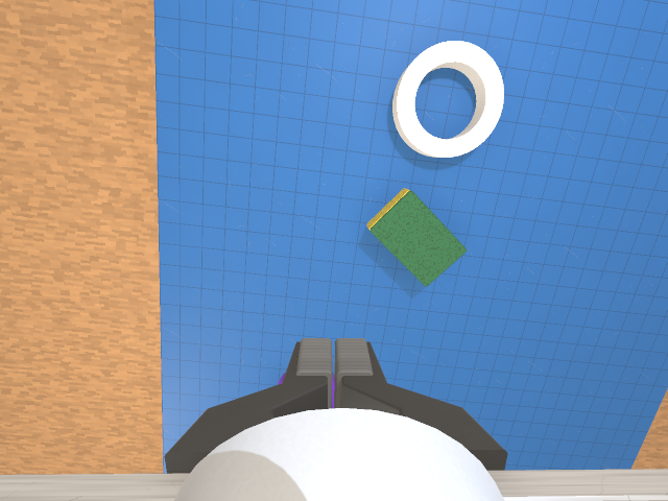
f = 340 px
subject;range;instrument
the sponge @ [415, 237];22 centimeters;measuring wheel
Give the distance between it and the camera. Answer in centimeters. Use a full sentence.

The range from the camera to the sponge @ [415, 237] is 22 cm.

